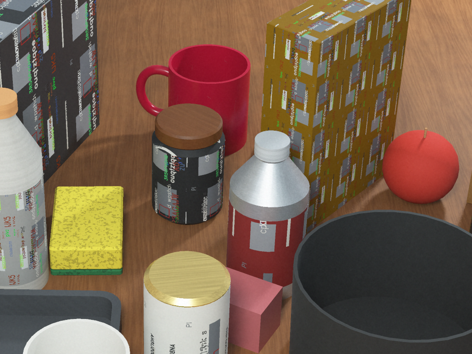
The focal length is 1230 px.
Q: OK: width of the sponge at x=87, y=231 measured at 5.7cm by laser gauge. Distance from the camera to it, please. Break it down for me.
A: Physical span ≈ 5.7 cm (from the question)
Opposite edges: (51, 230), (123, 230)
Span in the image = 123 - 51 = 72 px
Distance from the camera = focal length * physical span / span in the image = 1230 * 5.7 / 72 = 97.4 cm
